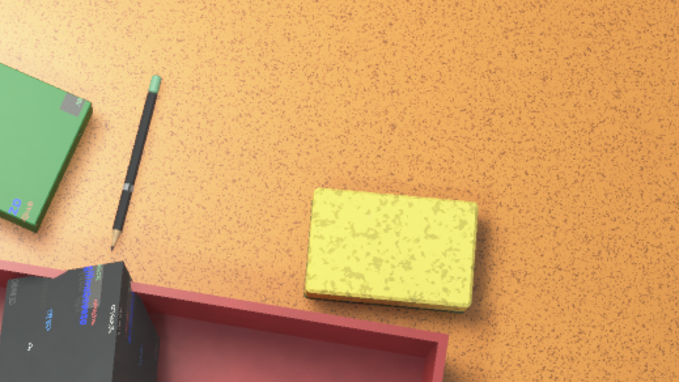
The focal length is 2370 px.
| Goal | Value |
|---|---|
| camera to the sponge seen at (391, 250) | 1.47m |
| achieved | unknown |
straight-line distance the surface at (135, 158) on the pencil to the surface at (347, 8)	0.17m
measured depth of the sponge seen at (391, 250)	1.53m
